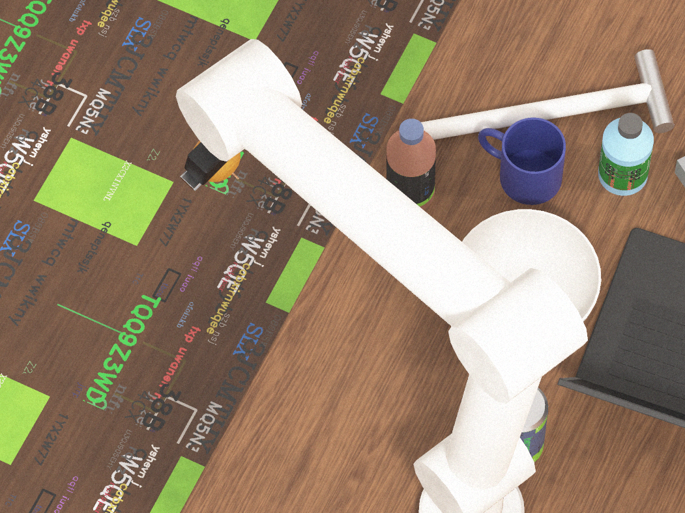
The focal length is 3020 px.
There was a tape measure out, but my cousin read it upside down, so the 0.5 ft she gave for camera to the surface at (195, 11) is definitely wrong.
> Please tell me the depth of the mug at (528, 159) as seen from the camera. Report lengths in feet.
12.7
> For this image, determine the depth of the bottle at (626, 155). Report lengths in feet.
12.3
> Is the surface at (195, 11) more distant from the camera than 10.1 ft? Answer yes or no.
yes
